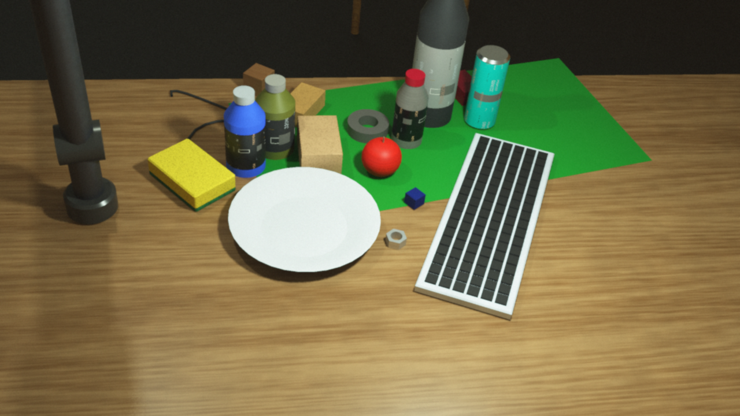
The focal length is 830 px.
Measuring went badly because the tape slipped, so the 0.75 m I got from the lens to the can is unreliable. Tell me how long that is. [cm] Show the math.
Depth ≈ 133.1 cm
Edges: (478, 129), (495, 46)
Size in pixels = √((495 − 478)² + (129 − 46)²) = 85 px
Actual size = depth × size in pixels ÷ focal length = 133.1 × 85 ÷ 830 = 13.6 cm
